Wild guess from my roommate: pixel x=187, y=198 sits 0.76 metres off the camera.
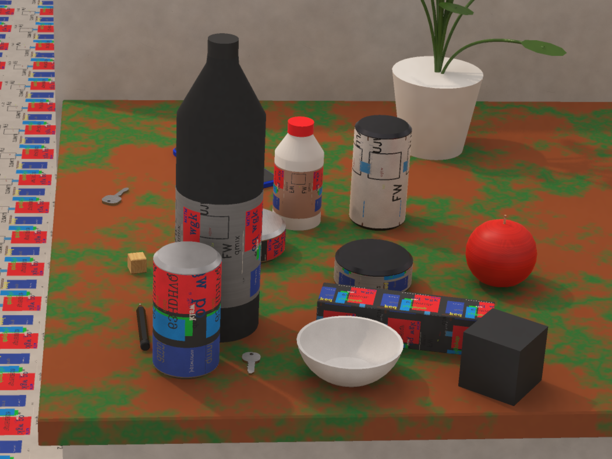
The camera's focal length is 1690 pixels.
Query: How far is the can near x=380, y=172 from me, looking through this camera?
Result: 1.94 metres.
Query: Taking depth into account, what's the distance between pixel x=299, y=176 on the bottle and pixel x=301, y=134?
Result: 0.05 metres.
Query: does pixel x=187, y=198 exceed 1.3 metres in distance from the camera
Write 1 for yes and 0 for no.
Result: 1
